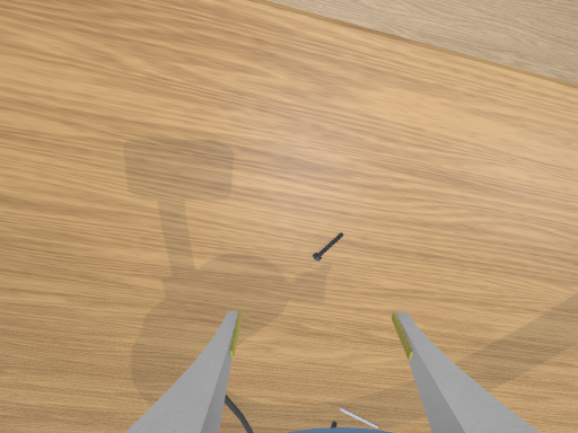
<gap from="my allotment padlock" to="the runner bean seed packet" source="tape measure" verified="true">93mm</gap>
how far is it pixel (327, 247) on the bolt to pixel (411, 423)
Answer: ~264mm
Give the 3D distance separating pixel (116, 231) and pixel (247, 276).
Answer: ~90mm
